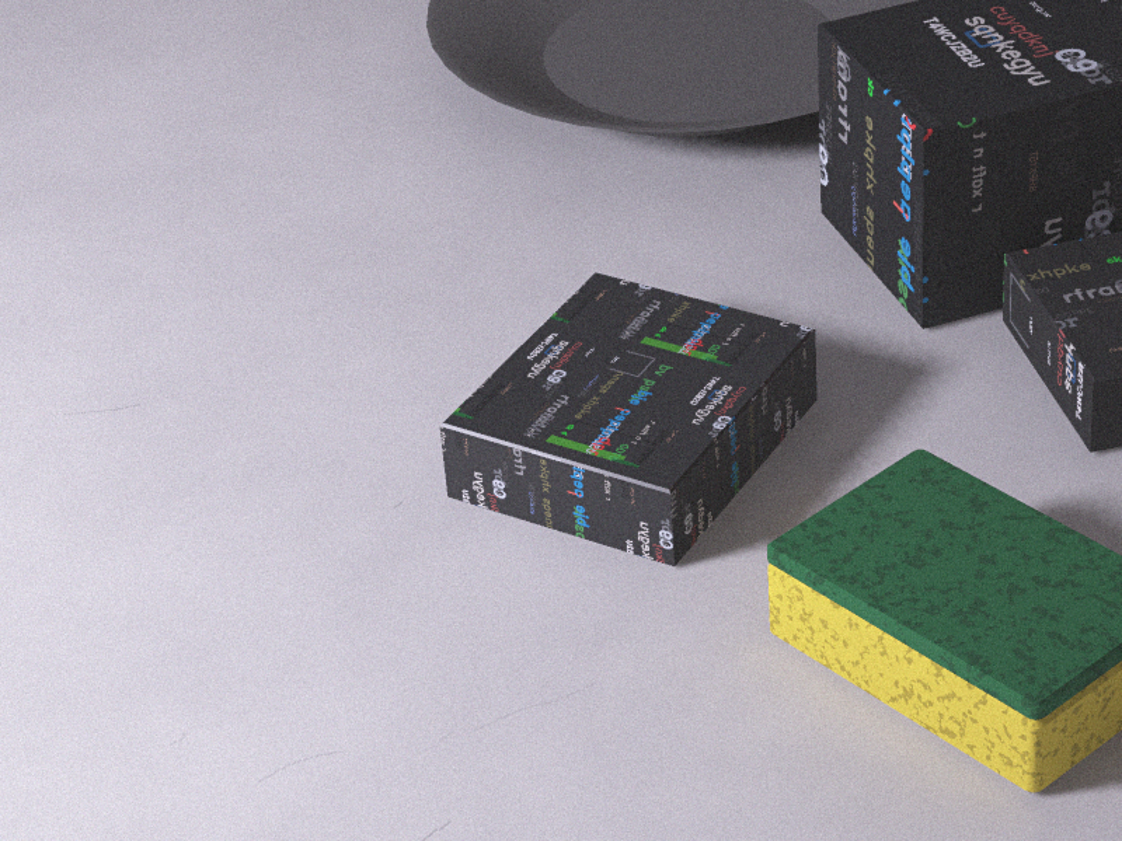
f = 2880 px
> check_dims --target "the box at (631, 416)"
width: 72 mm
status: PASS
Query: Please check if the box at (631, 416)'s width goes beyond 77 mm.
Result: Nope.
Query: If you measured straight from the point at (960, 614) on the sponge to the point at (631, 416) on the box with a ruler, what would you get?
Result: 112 mm.
